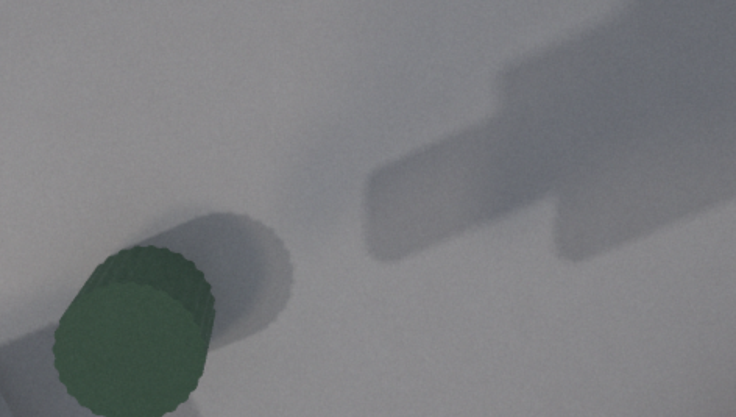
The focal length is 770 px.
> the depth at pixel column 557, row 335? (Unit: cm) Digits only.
18
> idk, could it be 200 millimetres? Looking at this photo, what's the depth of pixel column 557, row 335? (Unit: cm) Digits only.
18
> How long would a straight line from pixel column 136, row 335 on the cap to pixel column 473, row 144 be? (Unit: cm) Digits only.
7.9
